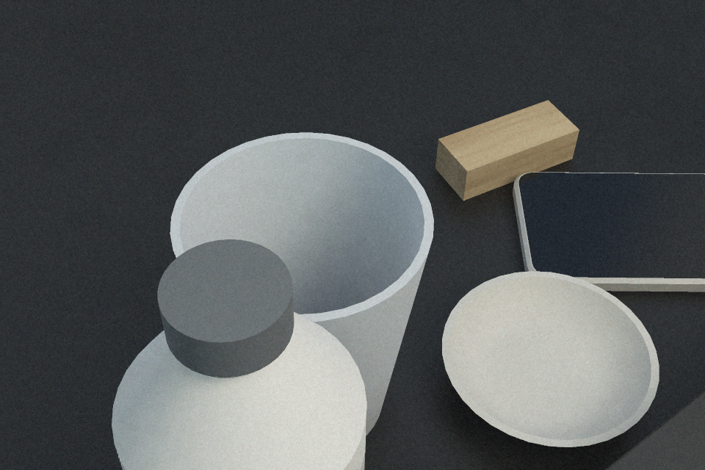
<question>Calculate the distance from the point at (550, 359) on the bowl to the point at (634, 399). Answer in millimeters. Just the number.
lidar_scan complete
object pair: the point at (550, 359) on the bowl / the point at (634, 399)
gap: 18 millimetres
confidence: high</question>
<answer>18</answer>
